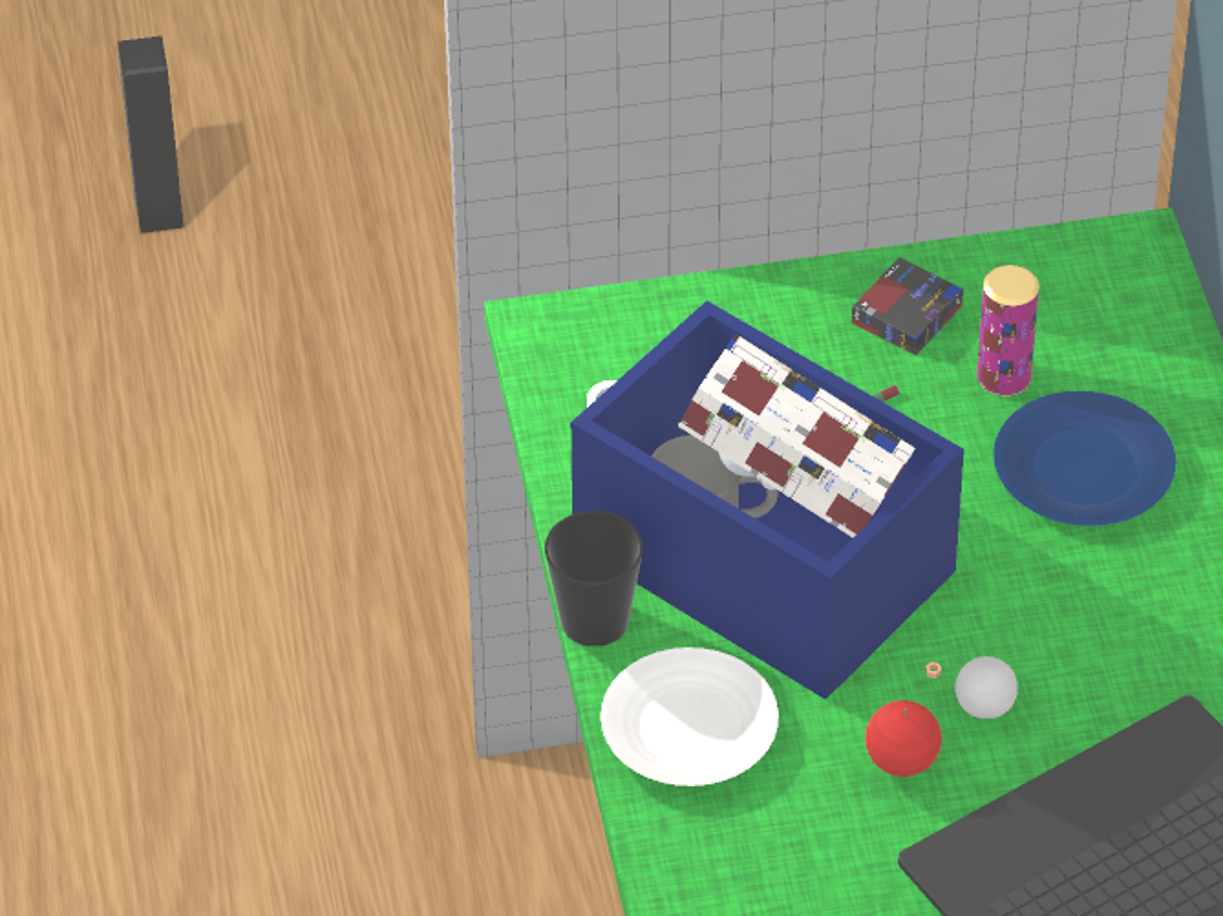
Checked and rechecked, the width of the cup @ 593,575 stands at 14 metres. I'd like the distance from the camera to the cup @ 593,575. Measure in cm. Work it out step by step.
14 metres can't be right, so I'll go by the picture.
Physical size: about 8.0 cm
Edges: (549, 569), (635, 586)
Size in the image = sqrt((635 - 549)^2 + (586 - 569)^2) = 88 px
Focal length: about 4800 px
Depth = focal length * physical size / size in the image = 4800 * 8.0 / 88 = 436.4 cm
